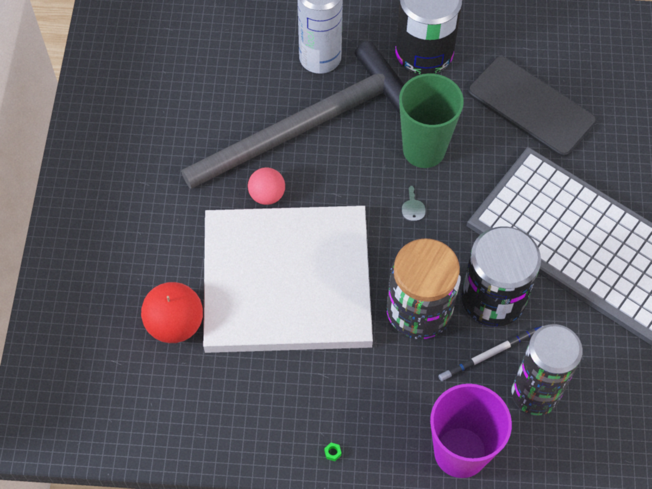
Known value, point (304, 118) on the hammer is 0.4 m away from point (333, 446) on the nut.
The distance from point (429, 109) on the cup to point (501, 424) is 0.4 m.
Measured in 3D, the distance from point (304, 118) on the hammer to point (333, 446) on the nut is 0.4 m.
